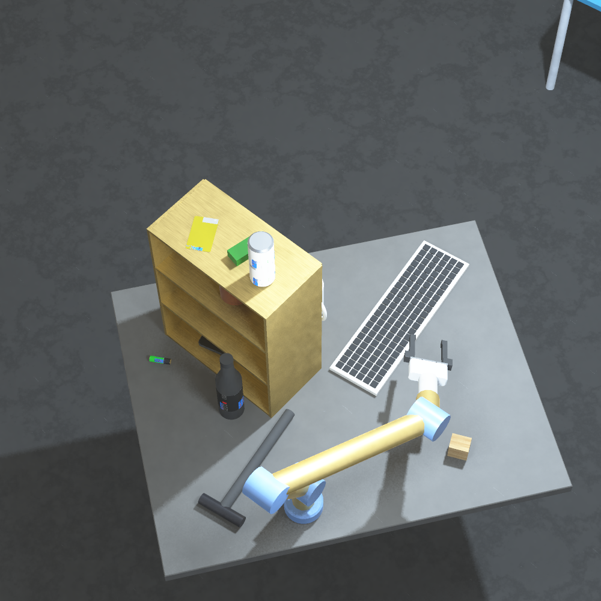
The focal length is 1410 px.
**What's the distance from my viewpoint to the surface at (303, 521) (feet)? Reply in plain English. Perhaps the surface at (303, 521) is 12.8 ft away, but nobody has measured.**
The surface at (303, 521) sits about 10.2 ft away.

